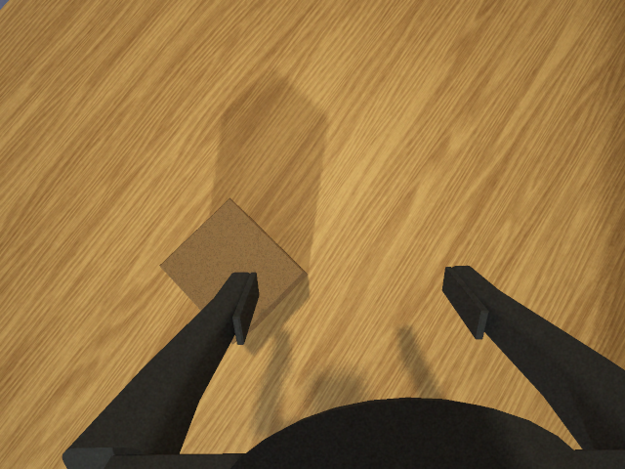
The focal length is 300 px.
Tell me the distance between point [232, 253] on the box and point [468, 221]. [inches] Approximately 7.3 inches
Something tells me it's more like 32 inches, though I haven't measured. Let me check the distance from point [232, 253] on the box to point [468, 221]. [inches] Approximately 7.3 inches
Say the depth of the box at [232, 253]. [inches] Approximately 7 inches
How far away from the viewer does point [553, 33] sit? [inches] Approximately 10.6 inches
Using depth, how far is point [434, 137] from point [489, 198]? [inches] Approximately 2.7 inches
